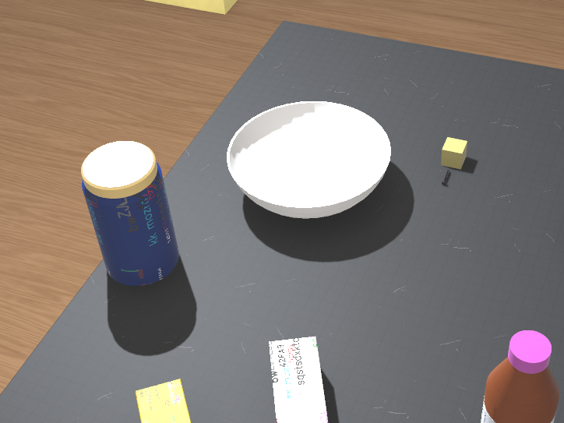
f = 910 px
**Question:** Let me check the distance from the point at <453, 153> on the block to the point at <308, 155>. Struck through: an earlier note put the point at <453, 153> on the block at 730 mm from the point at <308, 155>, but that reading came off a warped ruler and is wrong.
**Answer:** 174 mm

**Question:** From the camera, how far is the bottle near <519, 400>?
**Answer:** 676 mm

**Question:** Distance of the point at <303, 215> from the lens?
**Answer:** 981 mm

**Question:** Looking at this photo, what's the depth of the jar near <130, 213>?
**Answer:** 895 mm

